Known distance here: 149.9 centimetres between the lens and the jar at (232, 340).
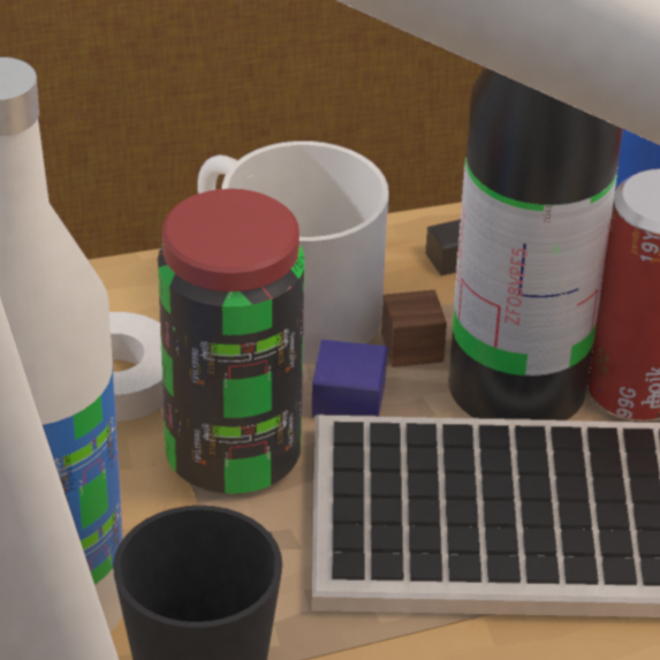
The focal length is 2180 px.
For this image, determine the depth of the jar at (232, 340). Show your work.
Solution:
Distance from the camera ~ 149.9 cm, as given
Answer: 149.9 cm
